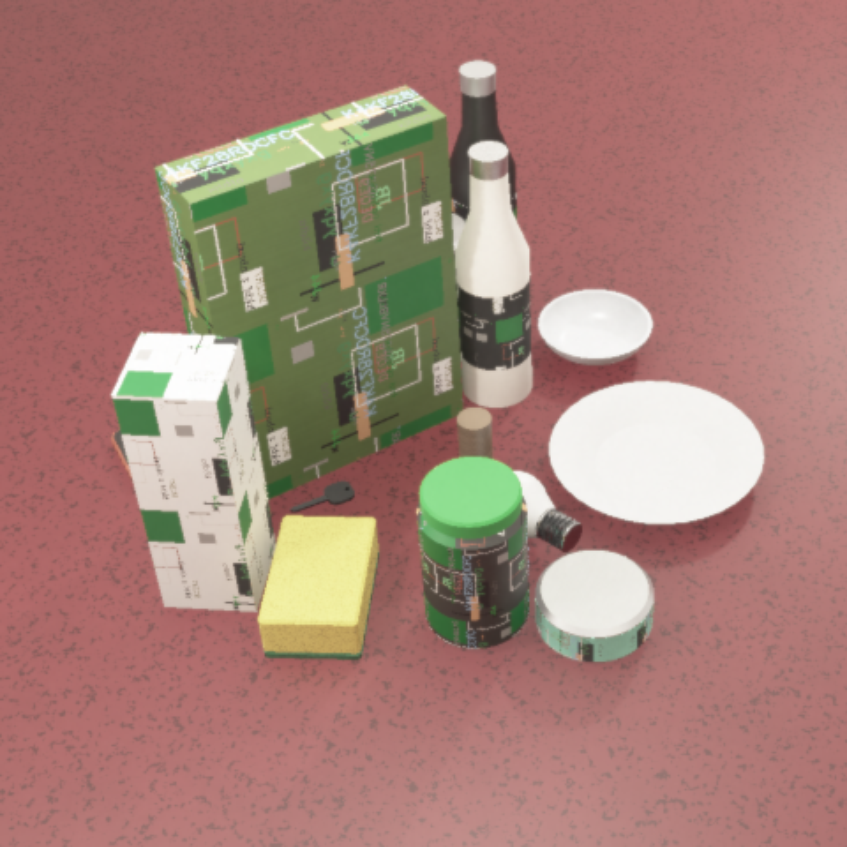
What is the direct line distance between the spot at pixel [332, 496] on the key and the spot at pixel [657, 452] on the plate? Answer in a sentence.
Measured in 3D, the distance from the spot at pixel [332, 496] on the key to the spot at pixel [657, 452] on the plate is 26.4 centimeters.

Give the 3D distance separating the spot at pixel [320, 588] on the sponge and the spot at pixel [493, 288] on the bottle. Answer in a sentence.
Measured in 3D, the distance from the spot at pixel [320, 588] on the sponge to the spot at pixel [493, 288] on the bottle is 28.6 centimeters.

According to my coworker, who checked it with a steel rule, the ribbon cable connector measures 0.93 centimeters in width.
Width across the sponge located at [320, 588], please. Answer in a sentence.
The width of the sponge located at [320, 588] is 7.4 centimeters.

